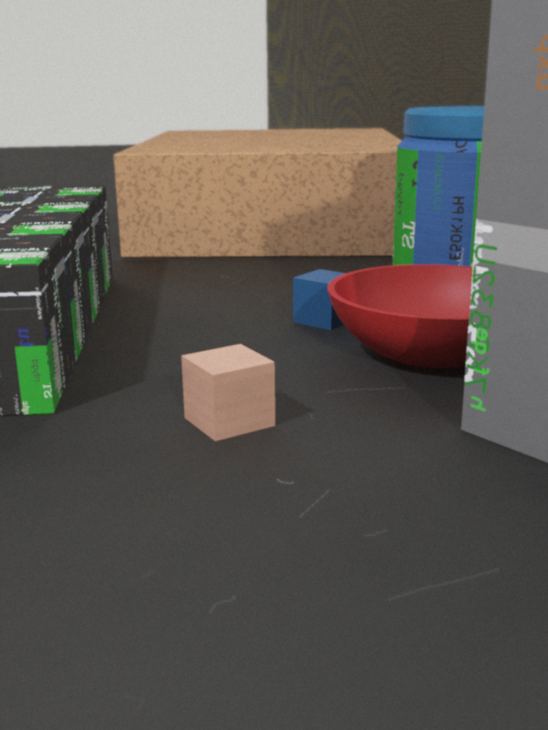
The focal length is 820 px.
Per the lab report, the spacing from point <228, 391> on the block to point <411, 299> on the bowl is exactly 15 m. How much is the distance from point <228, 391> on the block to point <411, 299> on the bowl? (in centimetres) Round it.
15 m can't be right. It looks like about 15 cm.
